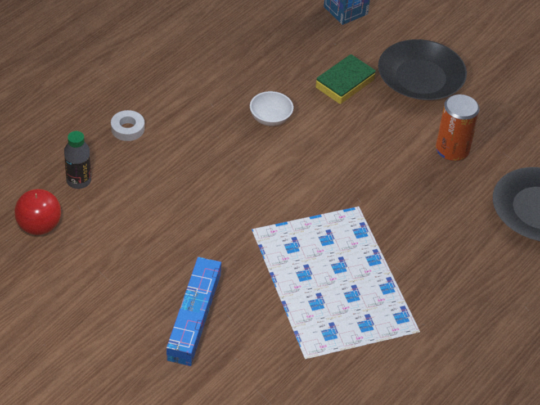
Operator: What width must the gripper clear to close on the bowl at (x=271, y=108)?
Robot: Approximately 0.08 m.
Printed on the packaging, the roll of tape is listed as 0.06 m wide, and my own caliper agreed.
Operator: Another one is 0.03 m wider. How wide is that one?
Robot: It works out to 0.09 m.
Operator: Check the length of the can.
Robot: It's 0.12 m long.
